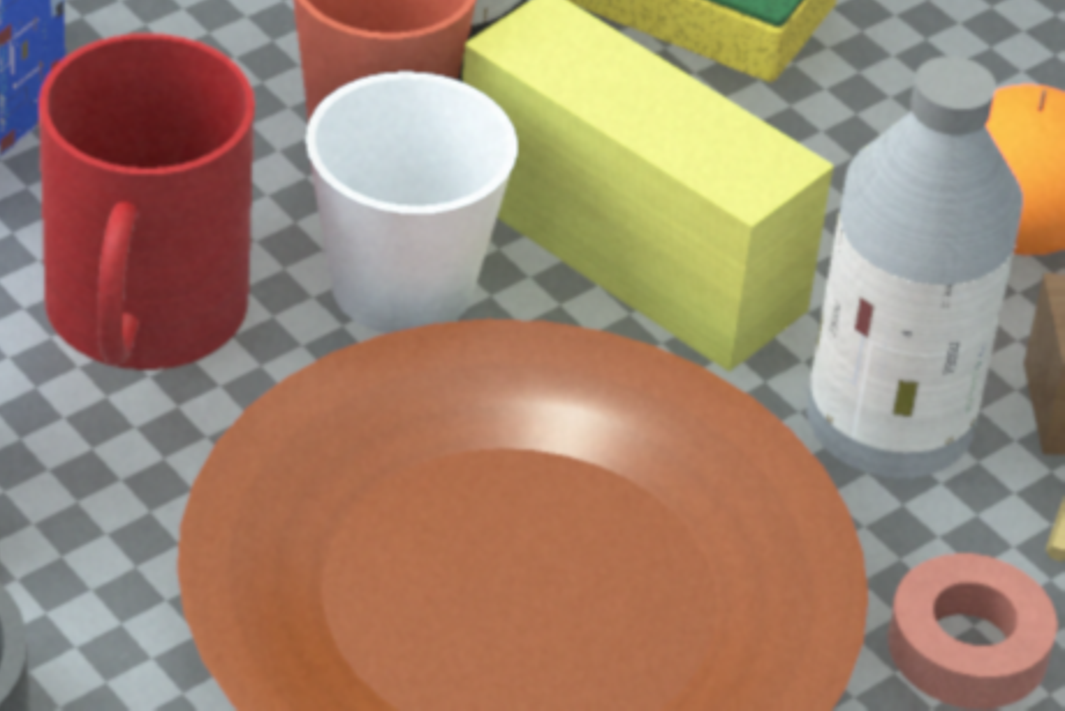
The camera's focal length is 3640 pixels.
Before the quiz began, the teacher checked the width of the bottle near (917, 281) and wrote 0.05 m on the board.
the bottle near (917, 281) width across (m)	0.05
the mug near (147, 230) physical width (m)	0.06
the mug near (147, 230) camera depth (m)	1.07
